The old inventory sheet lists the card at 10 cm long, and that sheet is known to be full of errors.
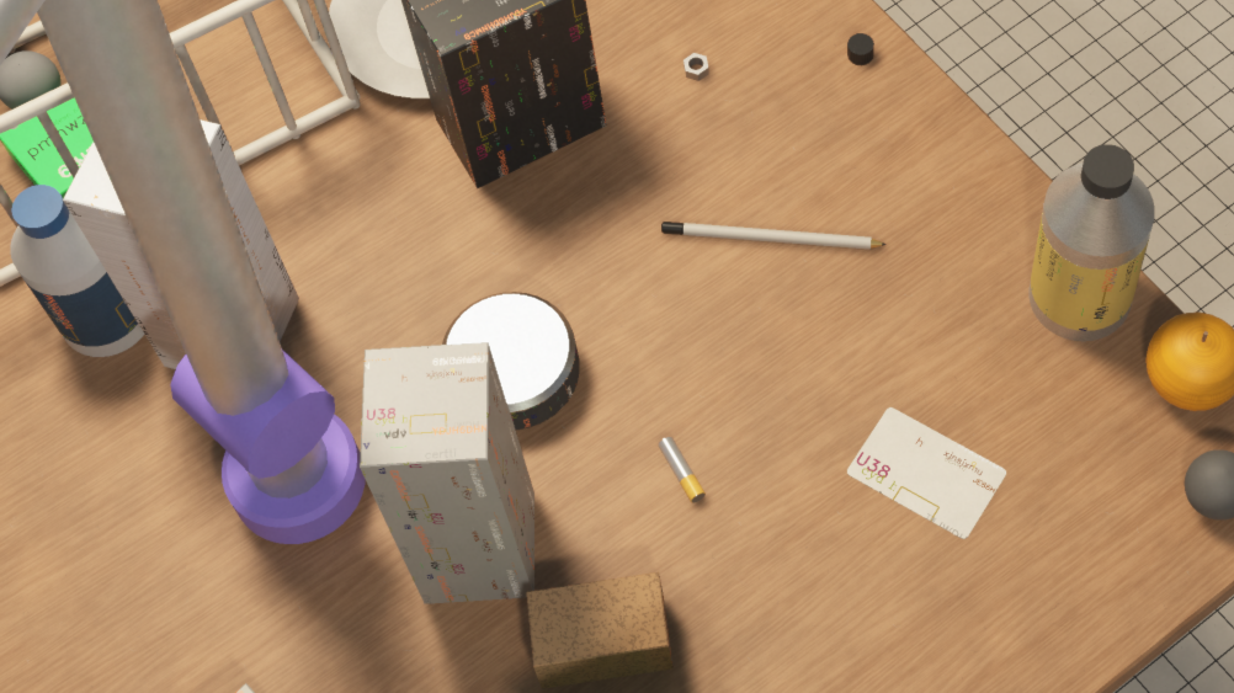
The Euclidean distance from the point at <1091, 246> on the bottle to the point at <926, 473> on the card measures 18 cm.
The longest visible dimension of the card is 8 cm.
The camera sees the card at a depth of 133 cm.
